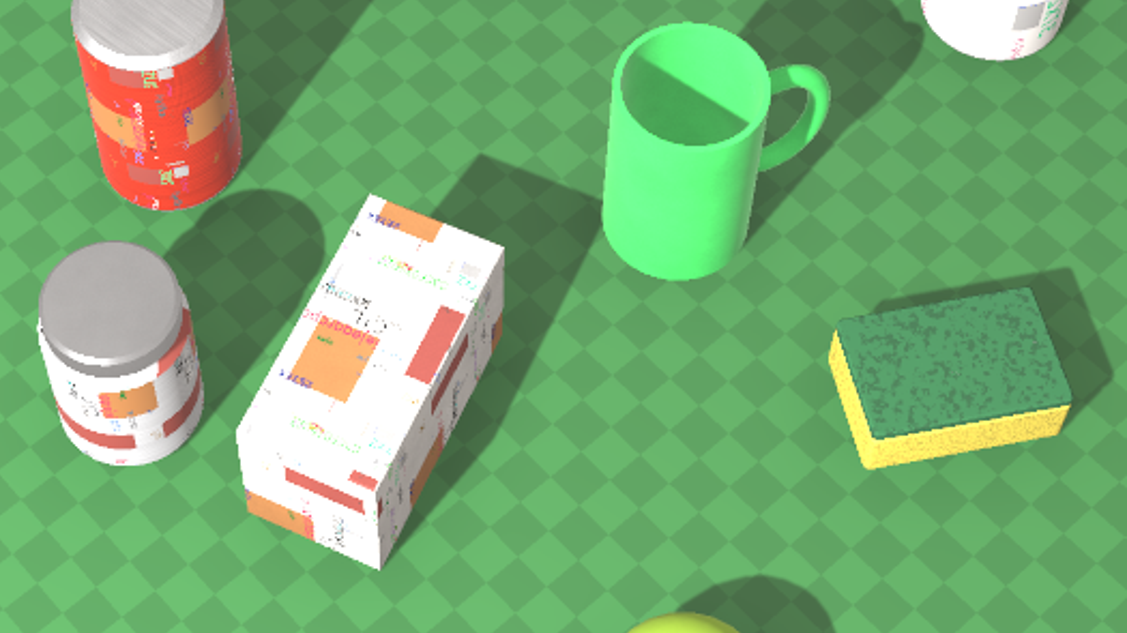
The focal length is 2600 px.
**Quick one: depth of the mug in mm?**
About 1098 millimeters from the camera.

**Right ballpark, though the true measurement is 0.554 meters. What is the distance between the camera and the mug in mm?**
It's 554 millimeters away.

